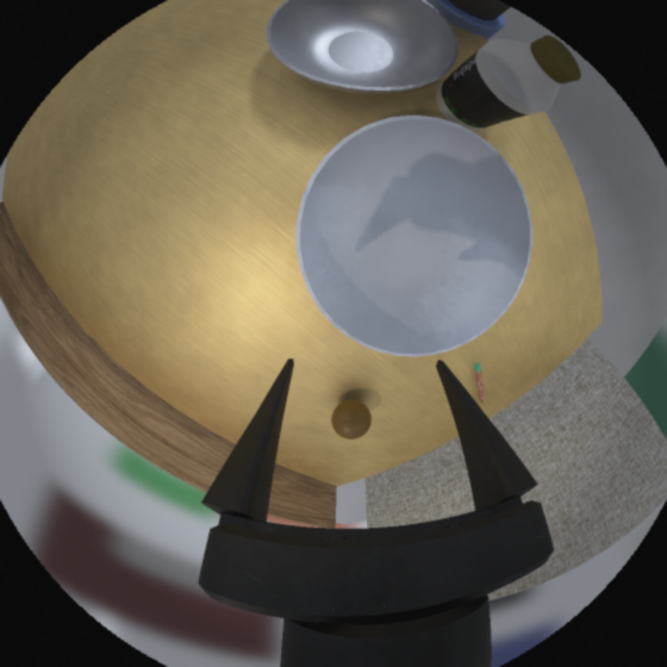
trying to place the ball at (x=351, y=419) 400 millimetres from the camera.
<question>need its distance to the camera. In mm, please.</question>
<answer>282 millimetres</answer>
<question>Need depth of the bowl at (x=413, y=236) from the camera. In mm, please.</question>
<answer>196 millimetres</answer>
